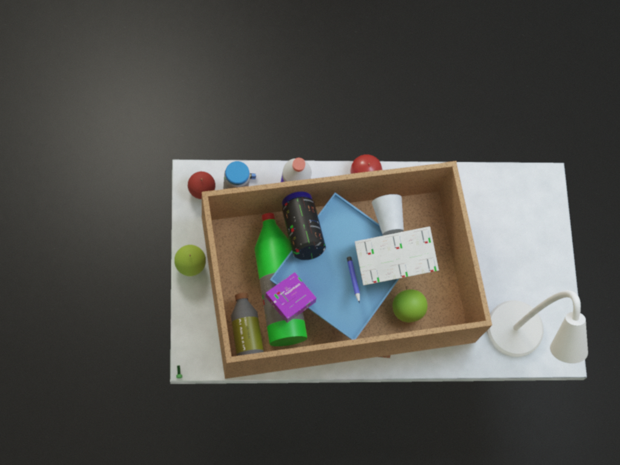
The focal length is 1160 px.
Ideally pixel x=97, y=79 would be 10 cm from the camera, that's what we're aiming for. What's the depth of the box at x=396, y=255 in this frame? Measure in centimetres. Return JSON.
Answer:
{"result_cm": 261}
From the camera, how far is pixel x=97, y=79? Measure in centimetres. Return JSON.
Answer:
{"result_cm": 361}
